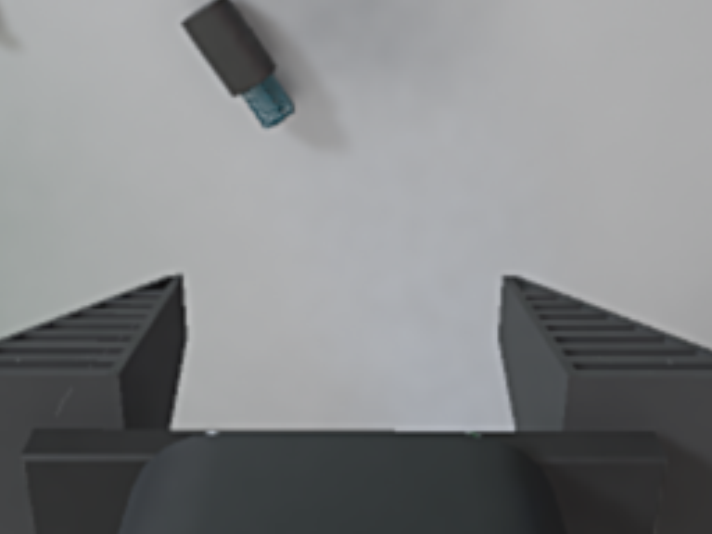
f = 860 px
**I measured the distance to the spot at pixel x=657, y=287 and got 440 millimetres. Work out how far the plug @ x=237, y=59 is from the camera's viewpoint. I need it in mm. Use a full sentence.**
The z-distance from the camera to the plug @ x=237, y=59 is 359 millimetres.

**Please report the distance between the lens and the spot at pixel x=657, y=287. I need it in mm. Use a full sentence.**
In camera coordinates, the spot at pixel x=657, y=287 has a depth of 440 millimetres.

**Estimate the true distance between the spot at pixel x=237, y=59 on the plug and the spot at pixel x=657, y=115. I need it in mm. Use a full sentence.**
The 3D distance between the spot at pixel x=237, y=59 on the plug and the spot at pixel x=657, y=115 comes to 195 millimetres.

